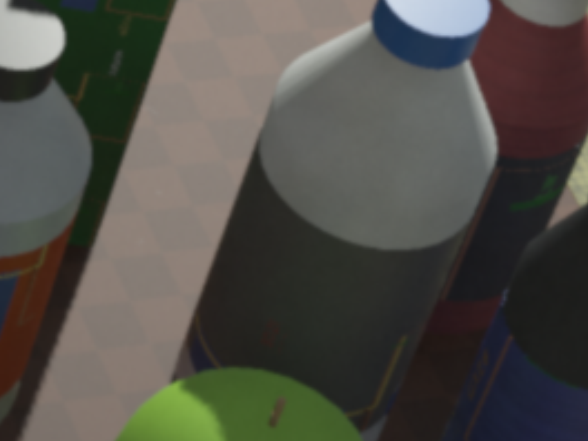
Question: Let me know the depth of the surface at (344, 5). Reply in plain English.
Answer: I'd say 1.427 m.

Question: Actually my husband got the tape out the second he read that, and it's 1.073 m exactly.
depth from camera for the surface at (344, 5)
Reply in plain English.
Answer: That's 1.073 m.

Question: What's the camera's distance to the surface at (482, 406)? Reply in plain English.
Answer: Depth: 0.93 m.

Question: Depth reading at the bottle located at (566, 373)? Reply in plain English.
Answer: 0.908 m from the camera.

